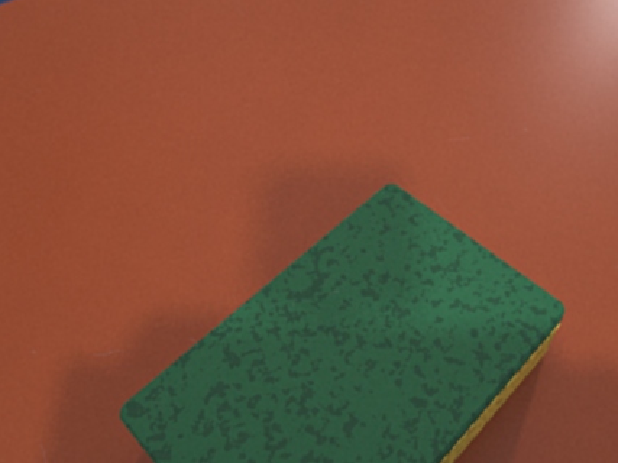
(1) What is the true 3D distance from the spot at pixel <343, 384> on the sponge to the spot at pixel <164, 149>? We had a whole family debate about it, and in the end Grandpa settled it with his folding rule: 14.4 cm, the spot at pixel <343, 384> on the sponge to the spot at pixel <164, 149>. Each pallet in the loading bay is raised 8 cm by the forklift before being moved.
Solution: 14.4 cm
